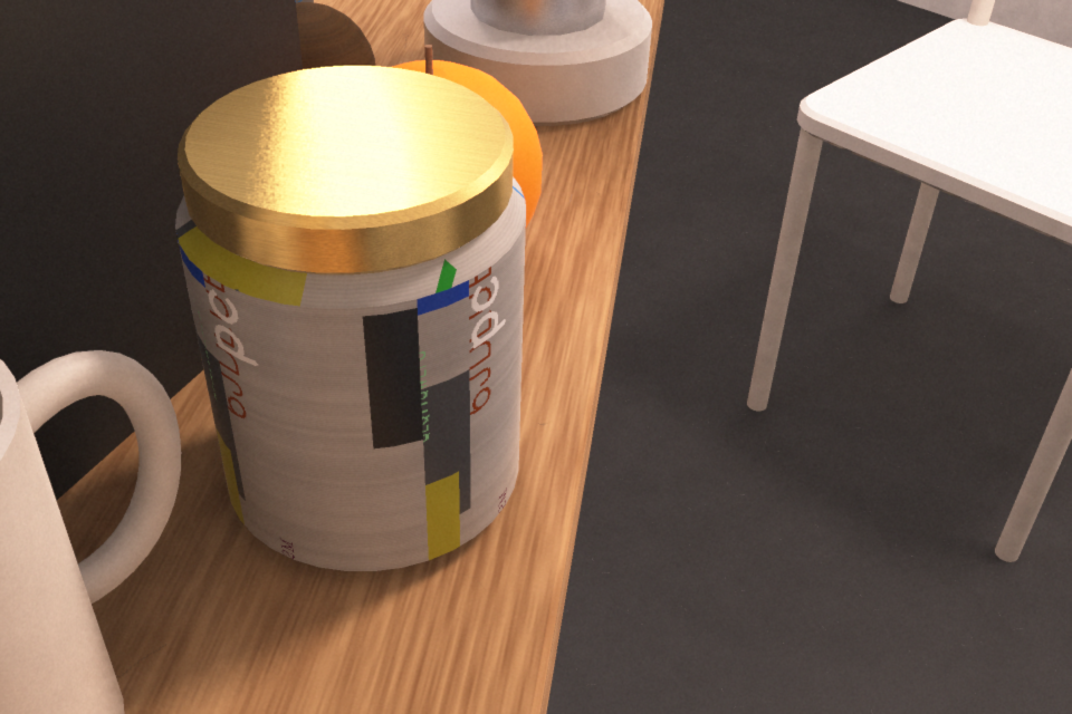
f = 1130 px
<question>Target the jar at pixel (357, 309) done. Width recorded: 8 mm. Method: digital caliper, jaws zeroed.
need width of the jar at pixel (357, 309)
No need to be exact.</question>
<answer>About 8cm, going by the photo. Is 8 mm a typo?</answer>
